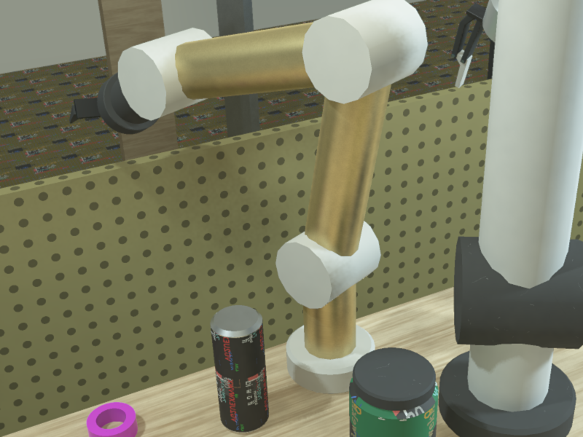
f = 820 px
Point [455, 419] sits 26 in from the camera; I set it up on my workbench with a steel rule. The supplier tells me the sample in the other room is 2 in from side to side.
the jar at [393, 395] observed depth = 22.5 in
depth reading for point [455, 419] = 26 in
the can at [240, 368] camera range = 25.4 in
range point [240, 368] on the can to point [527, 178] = 10.3 in
